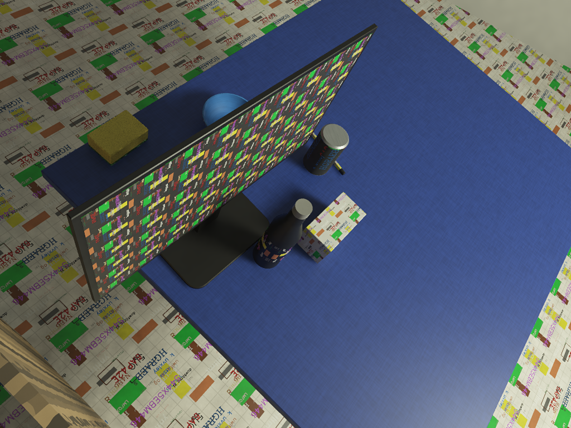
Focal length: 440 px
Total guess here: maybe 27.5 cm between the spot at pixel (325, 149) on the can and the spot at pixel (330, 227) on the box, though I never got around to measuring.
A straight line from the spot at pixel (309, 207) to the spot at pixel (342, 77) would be 22.9 cm long.
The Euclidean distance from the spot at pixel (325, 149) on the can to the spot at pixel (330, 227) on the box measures 17.2 cm.
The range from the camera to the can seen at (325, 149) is 94.7 cm.
